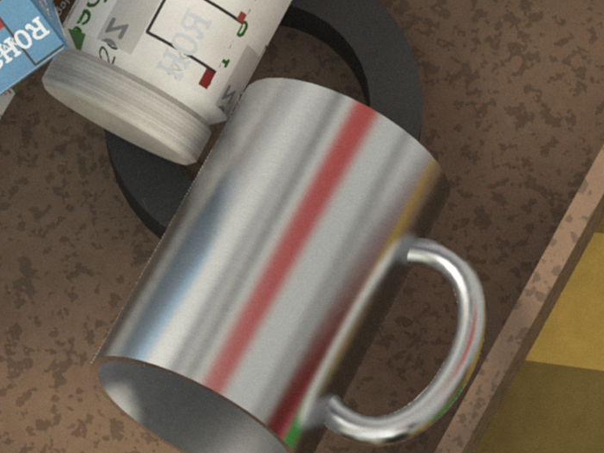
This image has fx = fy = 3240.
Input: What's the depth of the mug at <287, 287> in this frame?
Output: 103.8 cm
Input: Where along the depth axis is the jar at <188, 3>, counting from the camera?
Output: 108.3 cm
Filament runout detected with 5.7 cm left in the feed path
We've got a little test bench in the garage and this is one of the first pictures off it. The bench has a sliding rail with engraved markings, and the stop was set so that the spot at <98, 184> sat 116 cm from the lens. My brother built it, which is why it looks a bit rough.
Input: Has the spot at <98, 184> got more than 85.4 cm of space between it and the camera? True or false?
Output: true
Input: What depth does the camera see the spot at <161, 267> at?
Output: 105.3 cm
